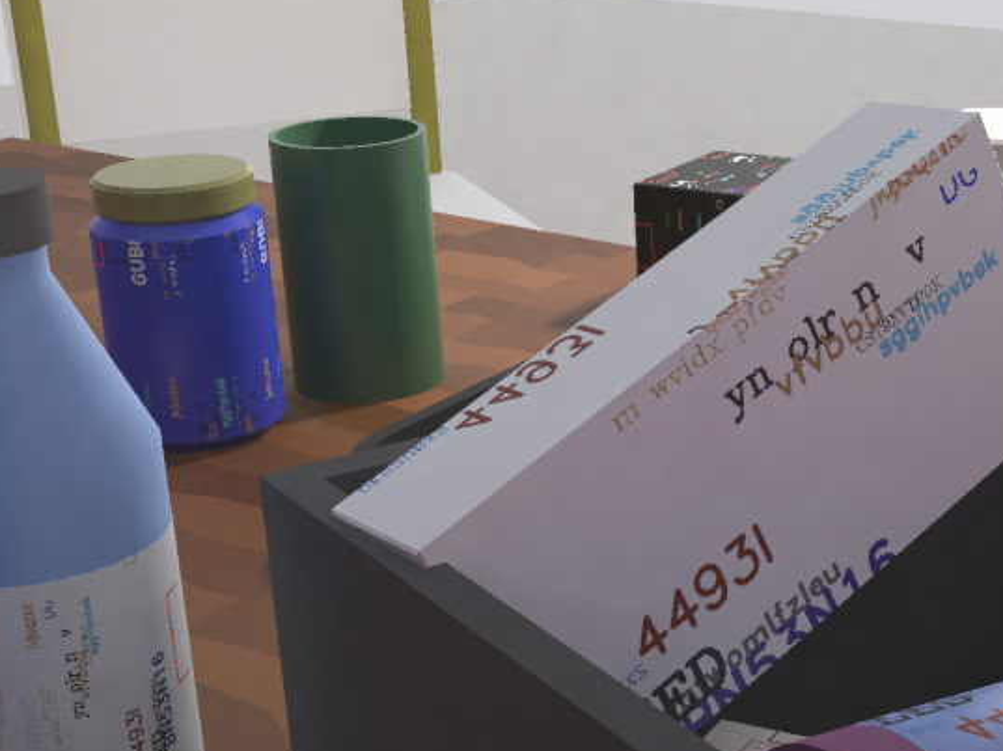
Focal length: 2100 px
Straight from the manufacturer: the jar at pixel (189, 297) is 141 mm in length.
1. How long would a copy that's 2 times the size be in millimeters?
282 mm
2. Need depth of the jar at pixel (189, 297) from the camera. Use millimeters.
969 mm
